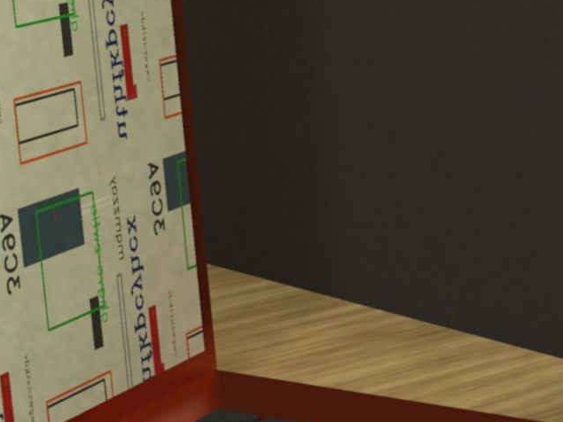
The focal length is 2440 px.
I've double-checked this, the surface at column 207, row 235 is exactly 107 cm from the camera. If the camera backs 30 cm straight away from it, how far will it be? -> That comes to 137 cm.
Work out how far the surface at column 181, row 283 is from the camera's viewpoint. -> That's 84.2 cm.
